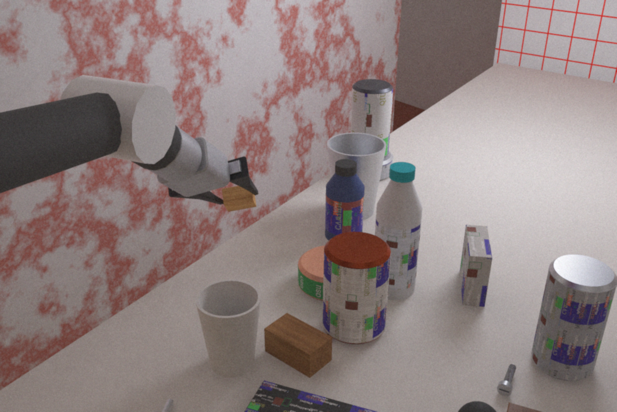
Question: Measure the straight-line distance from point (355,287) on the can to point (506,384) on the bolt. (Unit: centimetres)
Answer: 18.3

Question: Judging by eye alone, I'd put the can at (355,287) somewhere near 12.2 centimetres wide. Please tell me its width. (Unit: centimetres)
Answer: 7.2

